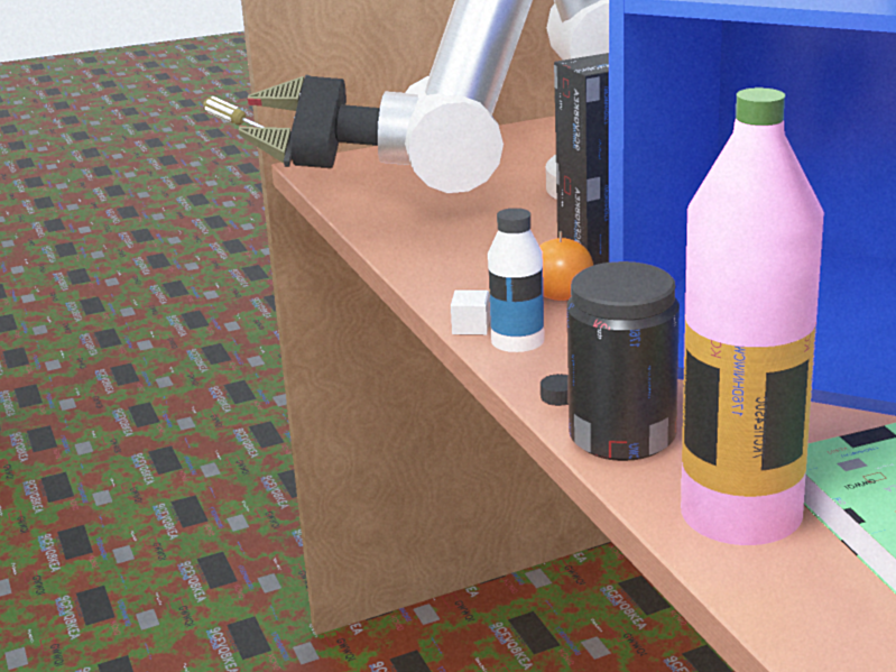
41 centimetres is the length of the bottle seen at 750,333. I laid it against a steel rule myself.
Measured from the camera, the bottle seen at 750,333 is 113.8 centimetres away.
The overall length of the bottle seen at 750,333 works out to 41 centimetres.
